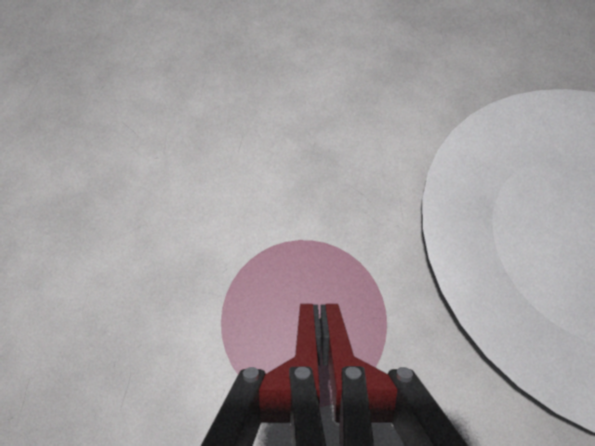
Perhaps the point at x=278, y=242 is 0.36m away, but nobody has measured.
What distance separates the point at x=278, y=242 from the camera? 0.264m.
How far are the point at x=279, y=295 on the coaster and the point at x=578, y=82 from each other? 0.311m.
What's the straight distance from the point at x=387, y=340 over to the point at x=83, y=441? 0.184m.
